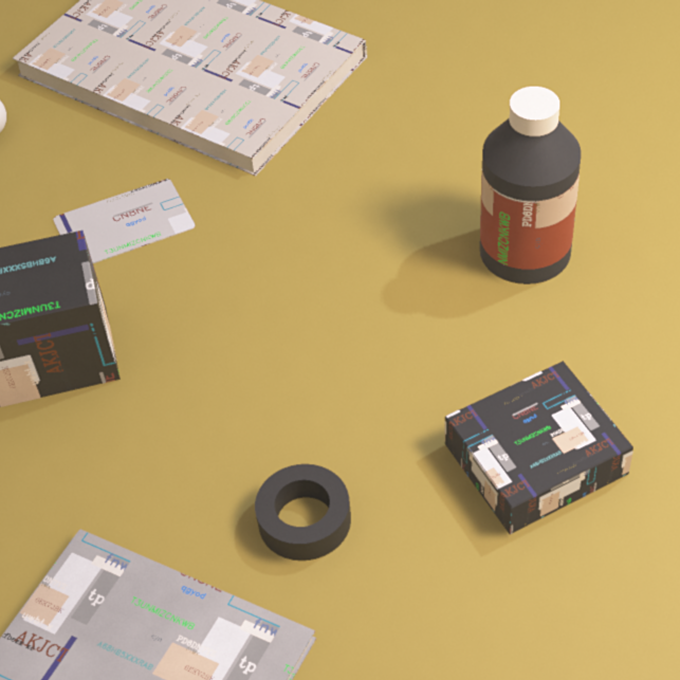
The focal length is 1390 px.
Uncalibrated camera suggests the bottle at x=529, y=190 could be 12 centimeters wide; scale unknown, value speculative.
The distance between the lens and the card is 97 centimeters.
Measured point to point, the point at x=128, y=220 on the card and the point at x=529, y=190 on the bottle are 29 centimeters apart.
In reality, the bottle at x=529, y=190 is 6 centimeters wide.
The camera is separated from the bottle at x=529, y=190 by 86 centimeters.
